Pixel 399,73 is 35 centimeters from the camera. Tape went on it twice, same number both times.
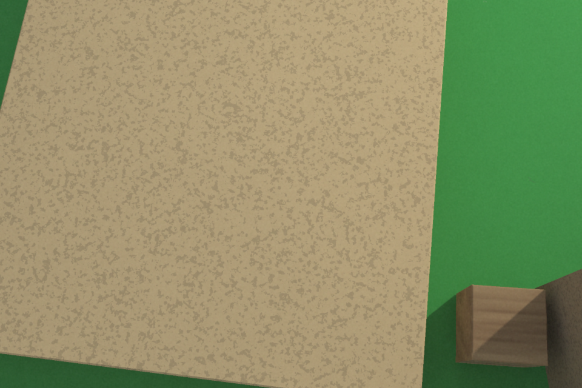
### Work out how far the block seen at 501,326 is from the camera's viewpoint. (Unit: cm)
The camera is separated from the block seen at 501,326 by 32.2 centimeters.

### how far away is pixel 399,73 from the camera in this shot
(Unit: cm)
The camera sees pixel 399,73 at a depth of 35 centimeters.

